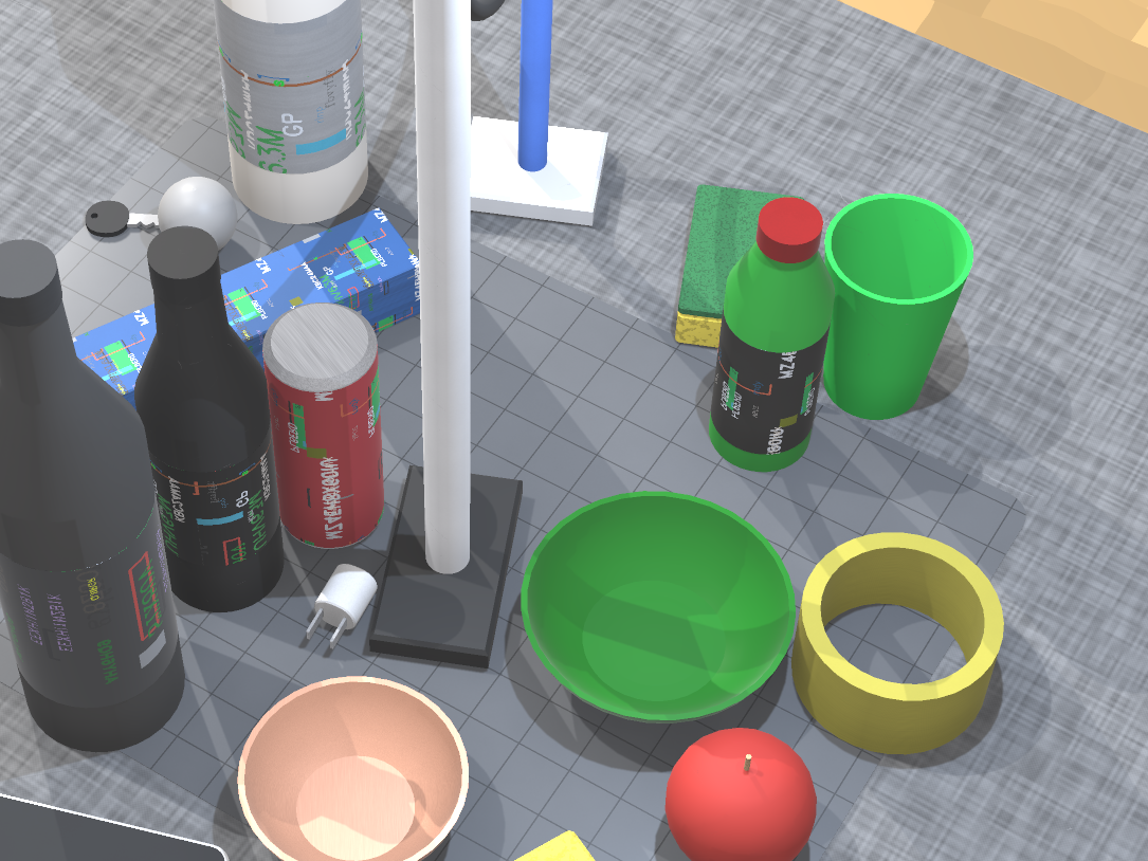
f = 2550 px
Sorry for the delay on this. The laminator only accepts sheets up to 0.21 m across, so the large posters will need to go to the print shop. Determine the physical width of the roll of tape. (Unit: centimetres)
9.2 cm
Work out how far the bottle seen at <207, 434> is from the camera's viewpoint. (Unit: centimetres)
113.1 cm
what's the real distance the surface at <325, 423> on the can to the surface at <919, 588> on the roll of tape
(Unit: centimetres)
29.9 cm
